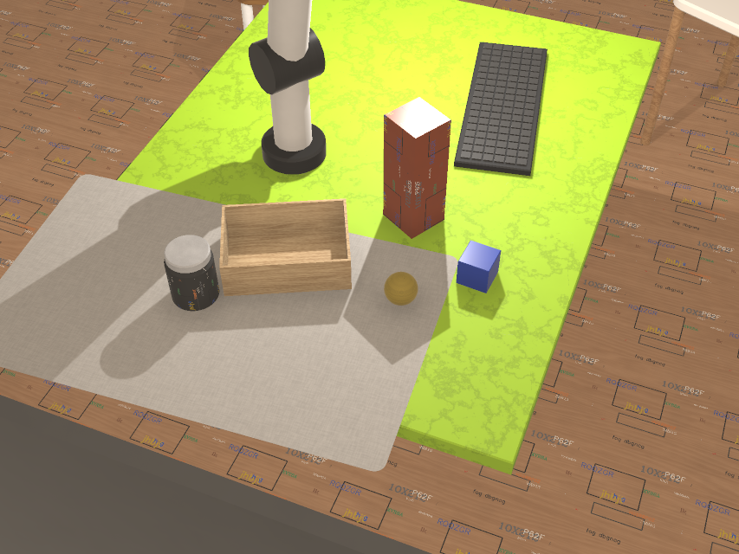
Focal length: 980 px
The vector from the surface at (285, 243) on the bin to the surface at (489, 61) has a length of 59 cm.
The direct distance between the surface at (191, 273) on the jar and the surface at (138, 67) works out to 178 cm.
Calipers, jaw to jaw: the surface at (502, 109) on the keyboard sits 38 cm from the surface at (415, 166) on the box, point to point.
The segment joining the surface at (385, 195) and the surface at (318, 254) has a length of 15 cm.
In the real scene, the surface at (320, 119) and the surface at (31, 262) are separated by 57 cm, point to point.
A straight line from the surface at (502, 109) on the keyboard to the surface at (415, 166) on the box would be 38 cm long.
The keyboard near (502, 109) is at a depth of 176 cm.
